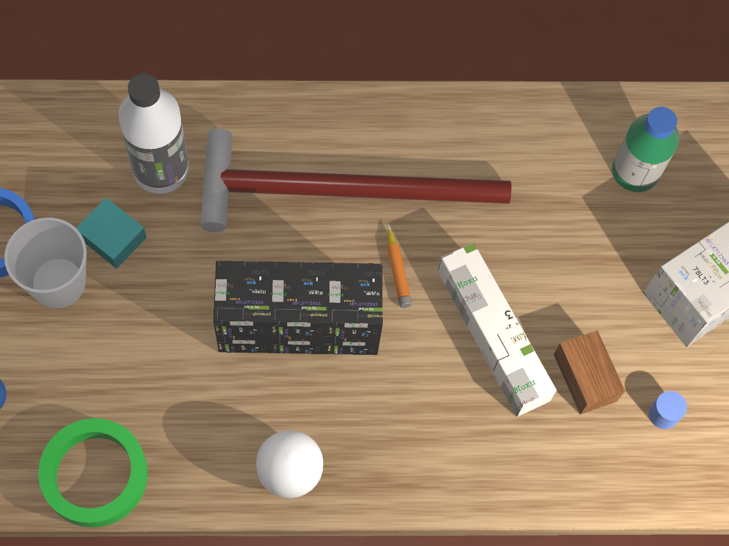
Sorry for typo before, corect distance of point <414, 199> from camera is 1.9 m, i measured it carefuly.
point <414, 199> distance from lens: 1.9 m
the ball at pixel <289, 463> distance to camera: 1.68 m
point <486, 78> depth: 2.92 m
